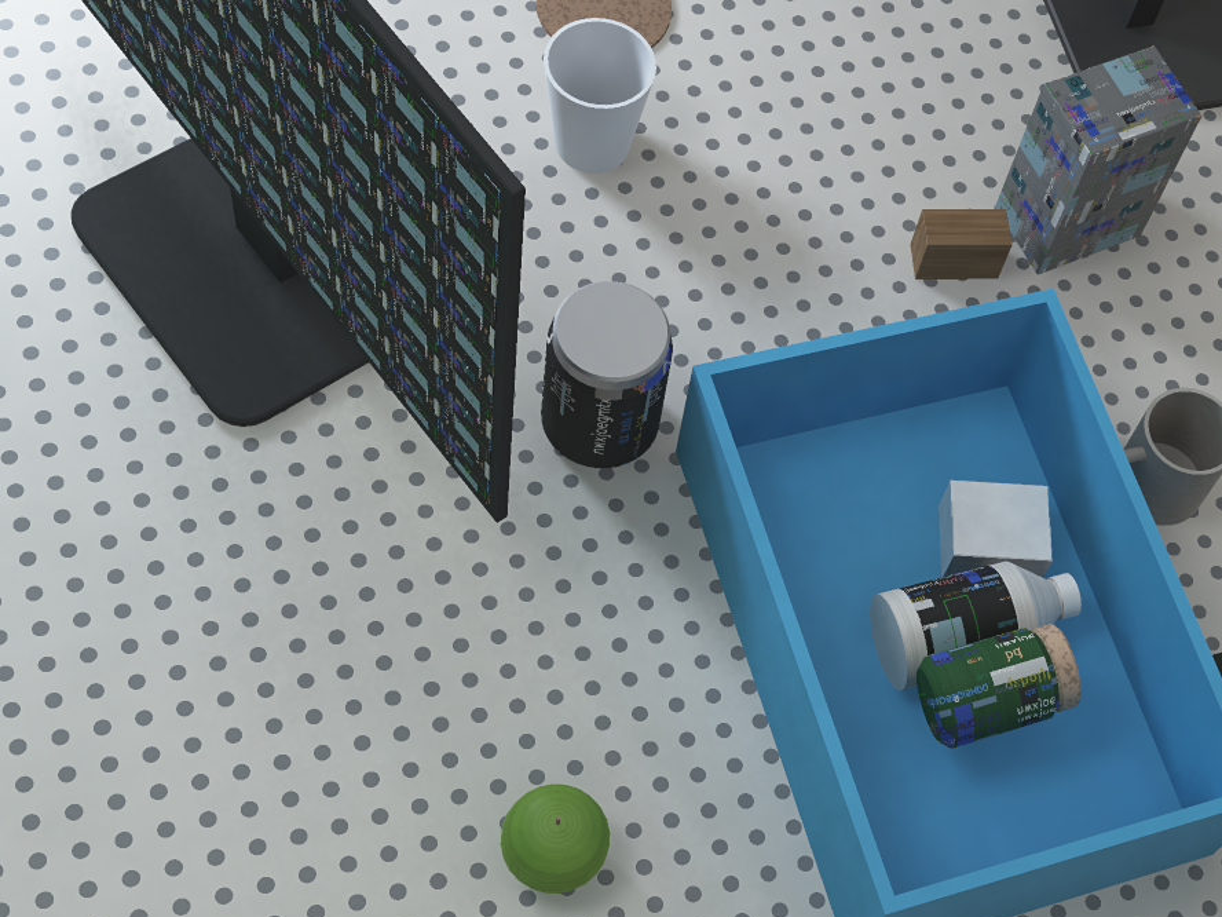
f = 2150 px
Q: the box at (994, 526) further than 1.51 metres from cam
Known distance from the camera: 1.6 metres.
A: Yes.
